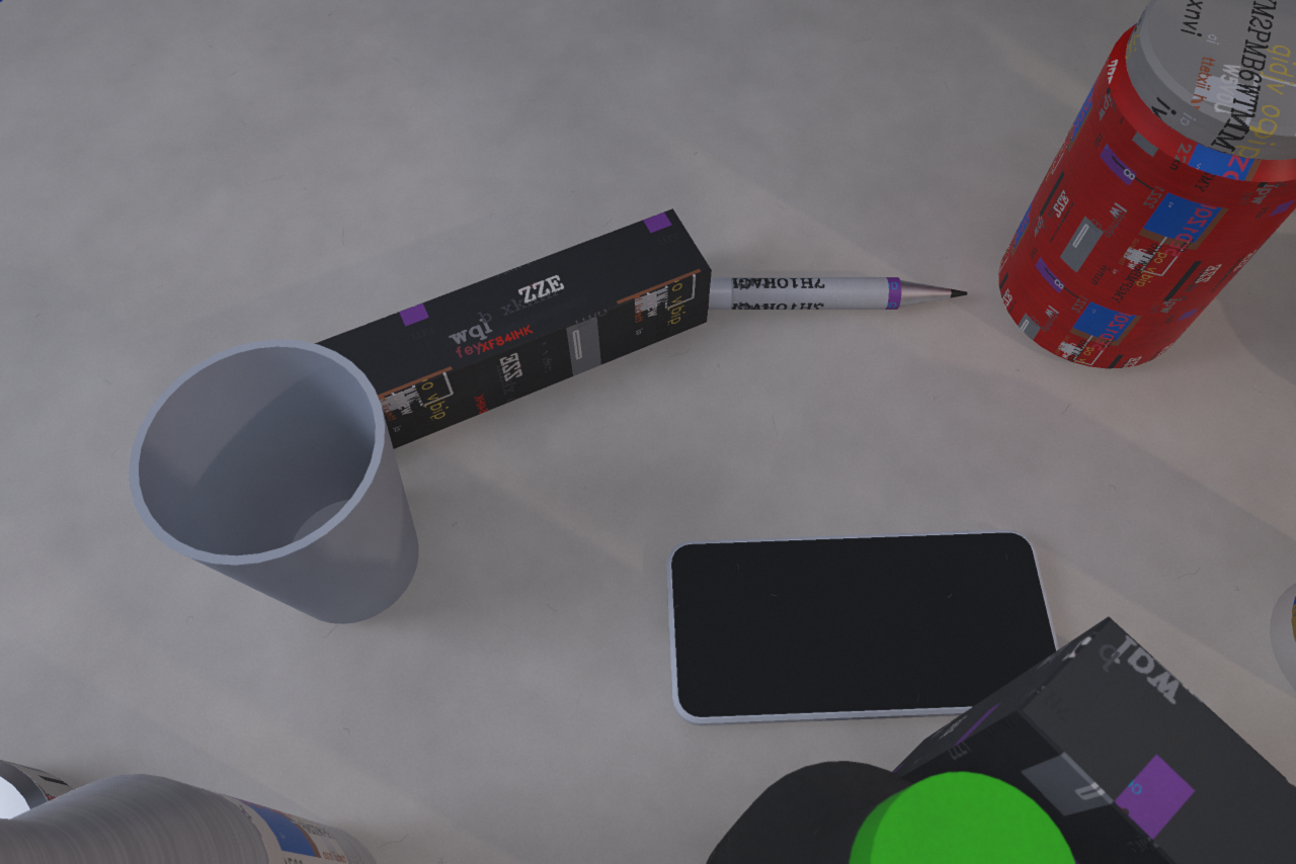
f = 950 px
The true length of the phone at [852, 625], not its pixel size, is 15.3 cm.
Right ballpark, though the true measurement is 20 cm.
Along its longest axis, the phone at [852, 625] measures 20 cm.
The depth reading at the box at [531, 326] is 52.8 cm.
